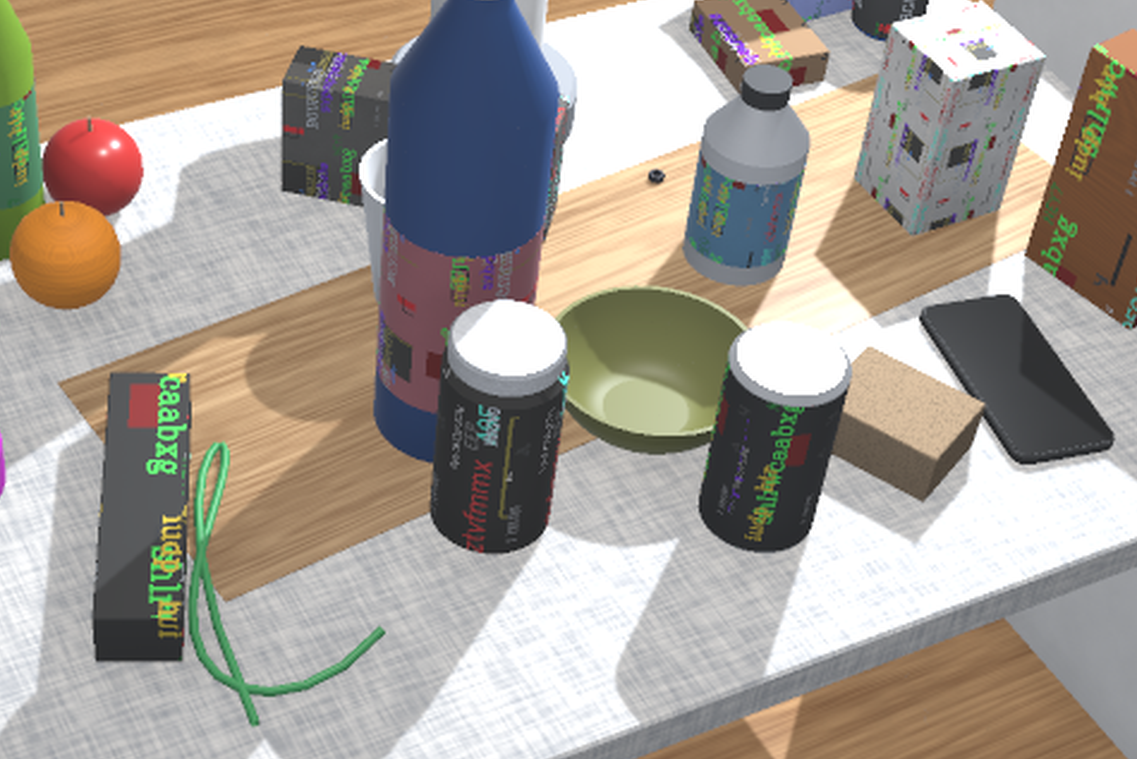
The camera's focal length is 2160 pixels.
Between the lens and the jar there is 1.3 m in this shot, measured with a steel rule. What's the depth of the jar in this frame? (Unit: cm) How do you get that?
Distance from the camera: about 130.0 cm (given)
No estimate is needed, so the answer is 130.0 cm.
